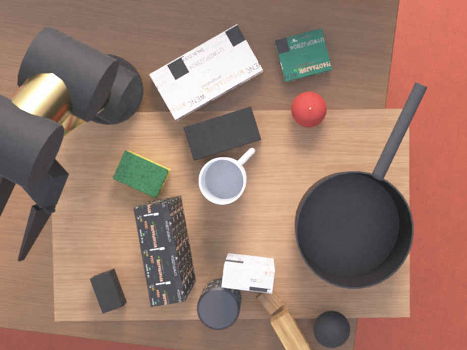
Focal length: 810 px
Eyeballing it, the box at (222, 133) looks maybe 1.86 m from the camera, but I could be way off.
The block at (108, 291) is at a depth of 1.44 m.
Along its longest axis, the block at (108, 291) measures 0.07 m.
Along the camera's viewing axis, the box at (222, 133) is 1.43 m out.
